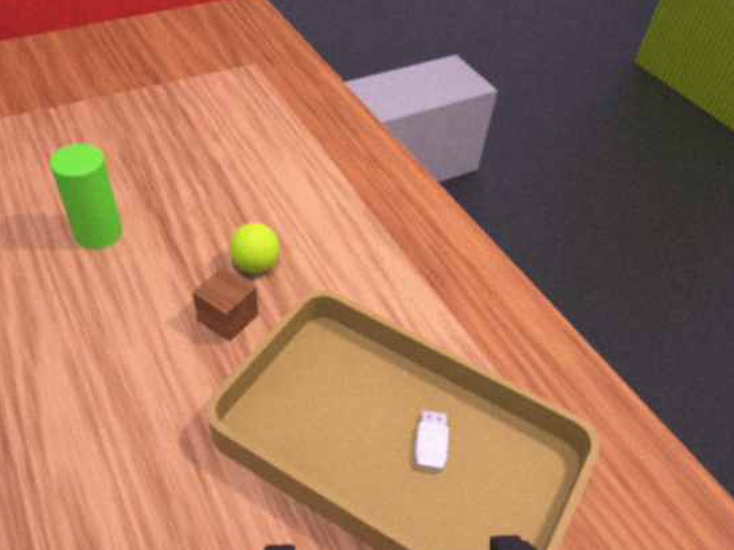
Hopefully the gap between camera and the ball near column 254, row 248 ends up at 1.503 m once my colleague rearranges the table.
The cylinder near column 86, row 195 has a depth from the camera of 0.452 m.
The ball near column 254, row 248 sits 0.46 m from the camera.
